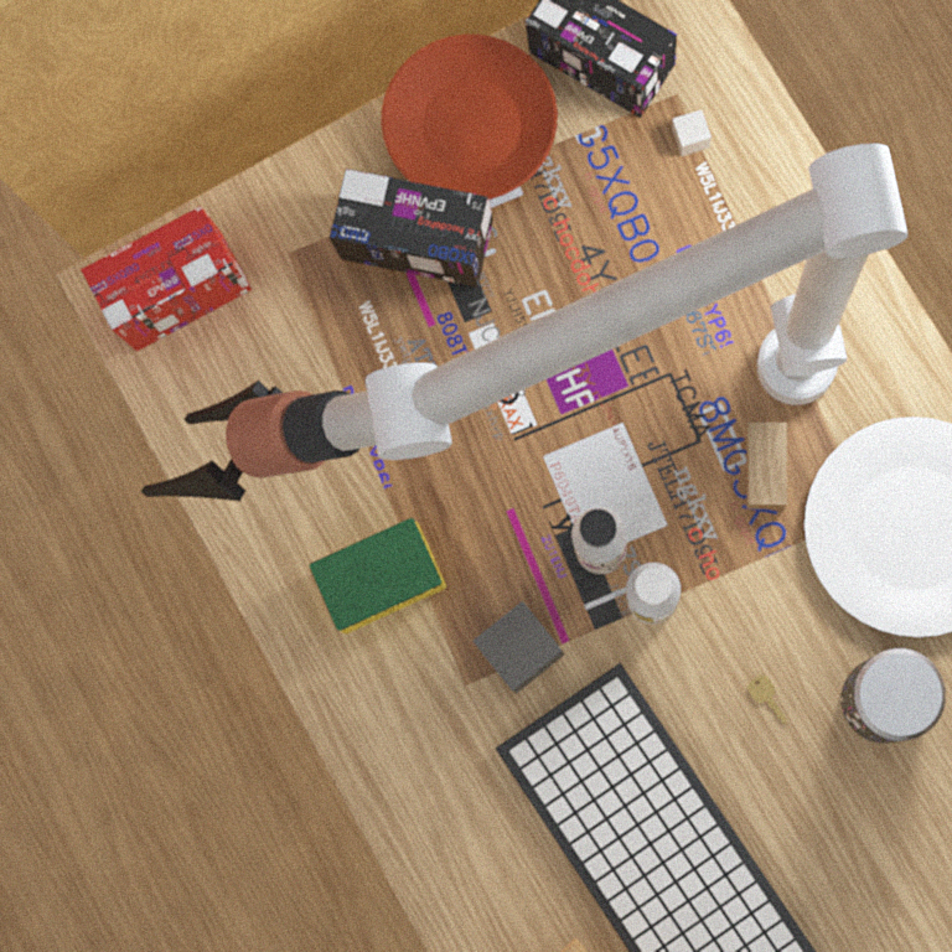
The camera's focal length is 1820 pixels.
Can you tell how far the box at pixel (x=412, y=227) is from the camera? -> 1.58 m
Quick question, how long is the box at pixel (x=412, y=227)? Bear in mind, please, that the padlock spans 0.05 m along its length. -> 0.13 m
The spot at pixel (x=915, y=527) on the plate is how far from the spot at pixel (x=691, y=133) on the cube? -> 0.4 m
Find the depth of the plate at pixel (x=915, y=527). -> 1.6 m
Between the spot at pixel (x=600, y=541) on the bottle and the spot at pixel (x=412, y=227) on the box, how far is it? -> 0.33 m
